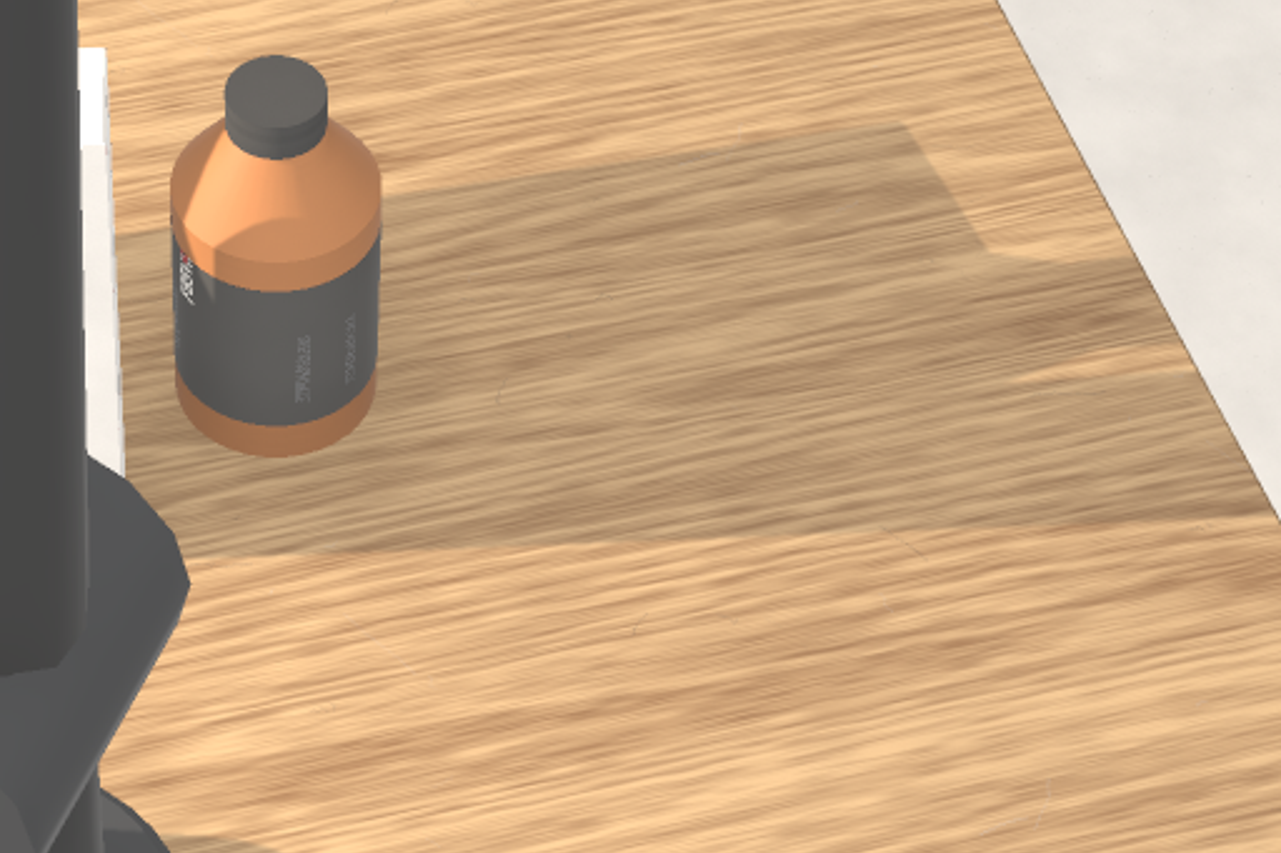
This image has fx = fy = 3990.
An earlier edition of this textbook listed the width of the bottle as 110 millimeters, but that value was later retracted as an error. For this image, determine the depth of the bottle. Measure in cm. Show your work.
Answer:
Physical span ≈ 6.1 cm
Endpoints: (173, 256), (379, 256)
Apparent span = 379 - 173 = 206 px
Distance from the camera = focal length × physical span / apparent span = 3990 × 6.1 / 206 = 118.2 cm
